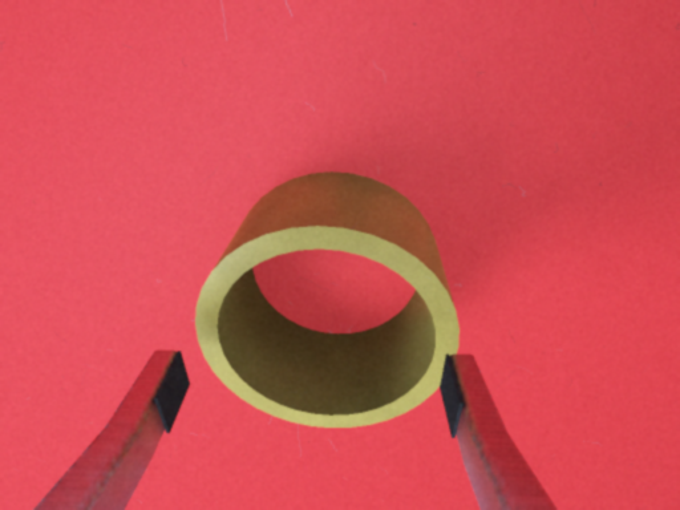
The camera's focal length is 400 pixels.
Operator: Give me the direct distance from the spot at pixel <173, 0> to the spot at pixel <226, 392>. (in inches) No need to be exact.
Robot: 7
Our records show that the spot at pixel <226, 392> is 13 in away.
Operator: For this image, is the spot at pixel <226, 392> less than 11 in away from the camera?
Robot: no
